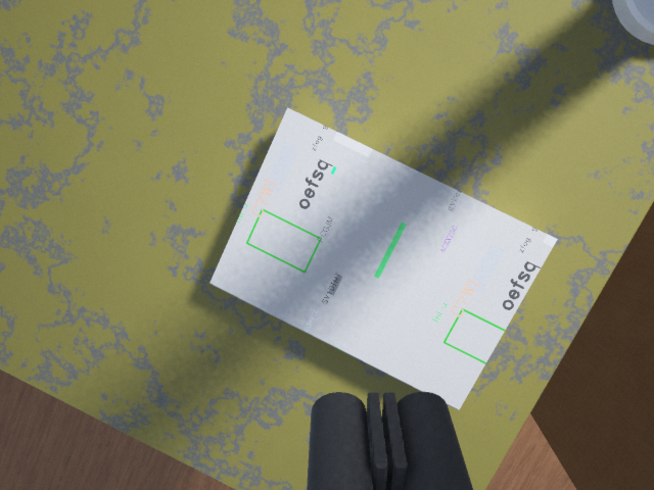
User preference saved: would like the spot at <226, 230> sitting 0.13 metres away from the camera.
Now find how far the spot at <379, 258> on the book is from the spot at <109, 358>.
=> 0.285 metres
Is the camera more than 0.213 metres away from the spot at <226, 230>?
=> yes
